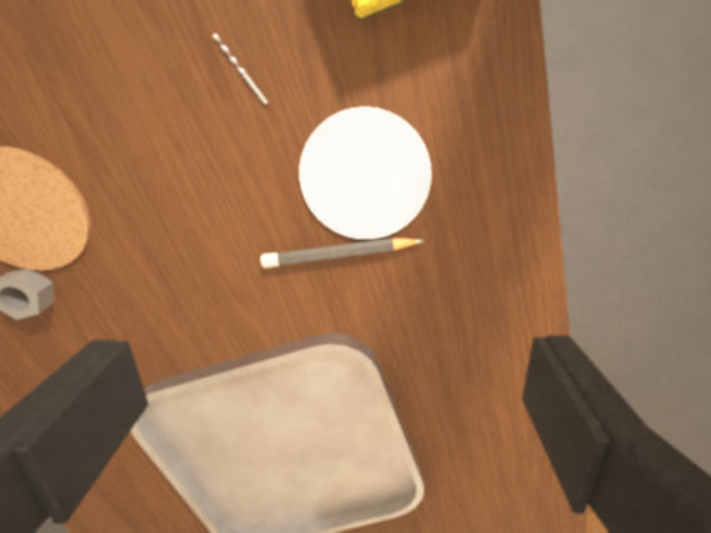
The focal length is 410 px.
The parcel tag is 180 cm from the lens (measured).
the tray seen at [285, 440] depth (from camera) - 39.8 cm
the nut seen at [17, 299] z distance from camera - 33.2 cm
